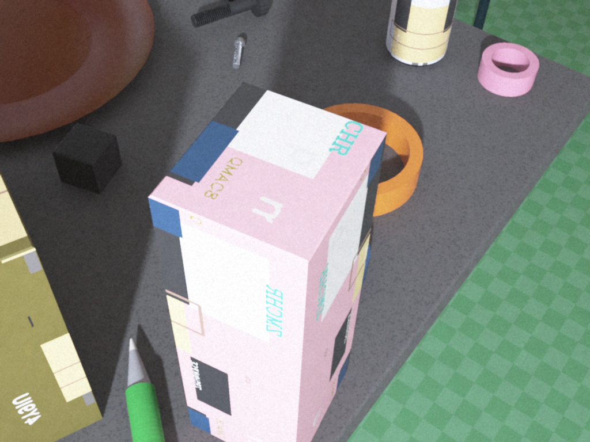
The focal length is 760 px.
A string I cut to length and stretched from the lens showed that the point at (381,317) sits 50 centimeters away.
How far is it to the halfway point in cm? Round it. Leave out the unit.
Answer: 25
